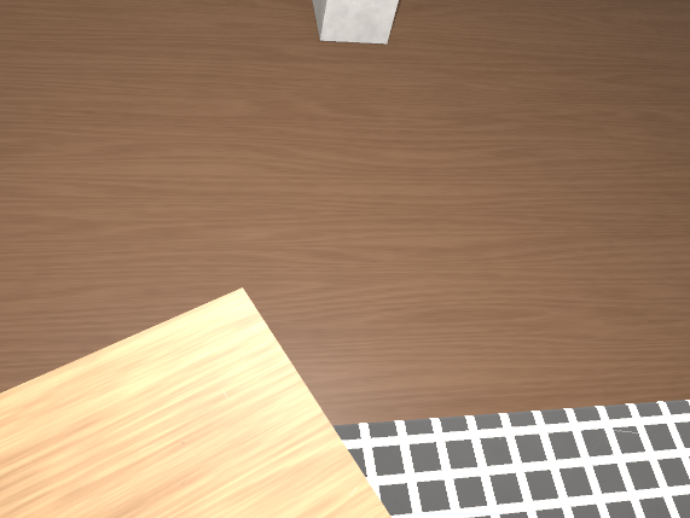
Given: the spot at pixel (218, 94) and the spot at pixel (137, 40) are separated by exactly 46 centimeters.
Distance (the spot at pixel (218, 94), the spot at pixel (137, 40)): 46 centimeters
